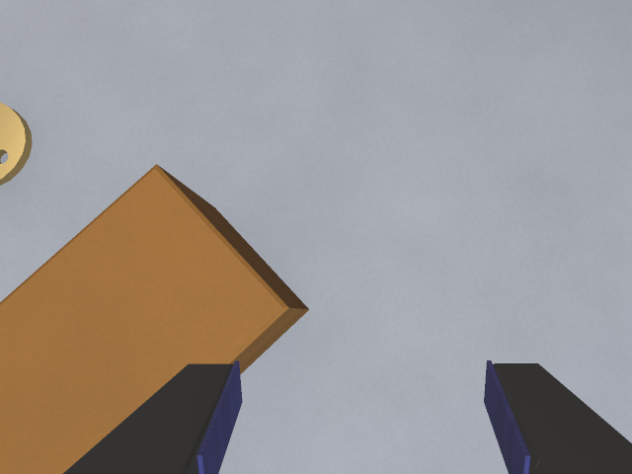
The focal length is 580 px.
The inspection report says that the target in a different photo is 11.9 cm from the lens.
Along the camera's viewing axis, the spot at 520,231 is 14.9 cm out.
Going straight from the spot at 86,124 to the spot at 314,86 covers 6.3 cm.
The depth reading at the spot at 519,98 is 15.4 cm.
